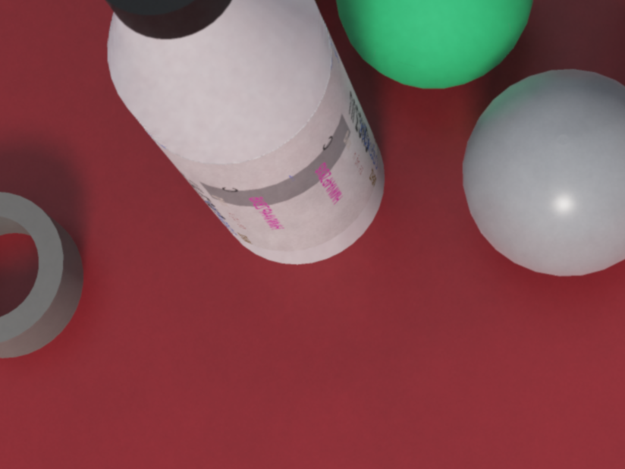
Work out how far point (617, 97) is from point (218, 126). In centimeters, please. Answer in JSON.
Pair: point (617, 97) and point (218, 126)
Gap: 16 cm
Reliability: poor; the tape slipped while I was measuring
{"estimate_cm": 11.7}
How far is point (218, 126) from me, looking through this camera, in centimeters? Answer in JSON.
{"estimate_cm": 37.1}
